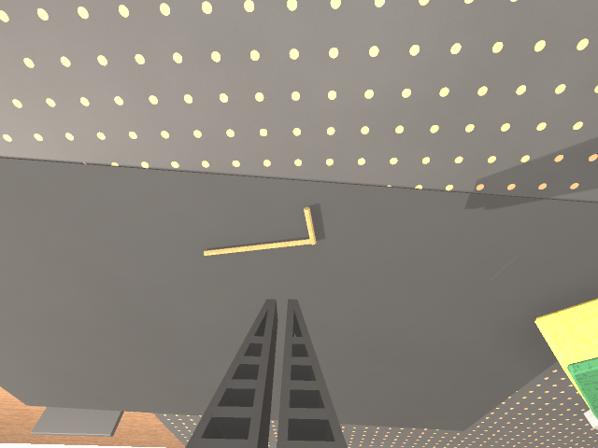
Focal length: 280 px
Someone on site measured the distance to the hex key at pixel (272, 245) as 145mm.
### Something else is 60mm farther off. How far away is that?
205mm

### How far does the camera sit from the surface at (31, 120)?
111mm

